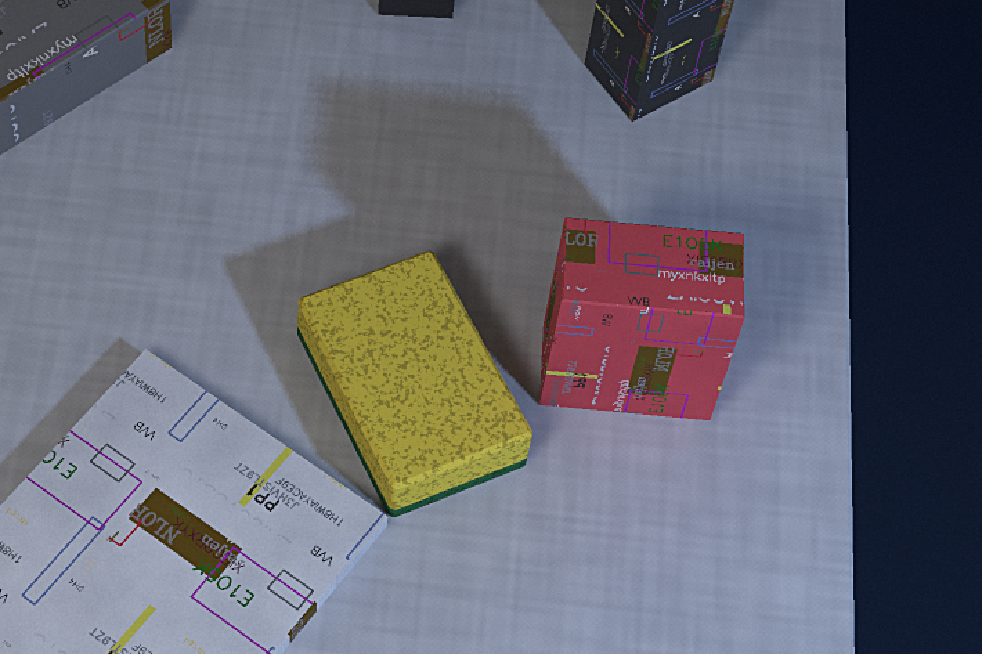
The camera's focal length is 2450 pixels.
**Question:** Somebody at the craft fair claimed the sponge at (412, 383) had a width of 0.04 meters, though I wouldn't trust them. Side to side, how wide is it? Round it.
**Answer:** Approximately 0.07 meters

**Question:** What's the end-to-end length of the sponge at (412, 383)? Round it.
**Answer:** Approximately 0.1 meters

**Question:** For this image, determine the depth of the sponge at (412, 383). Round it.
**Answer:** Approximately 1 meter

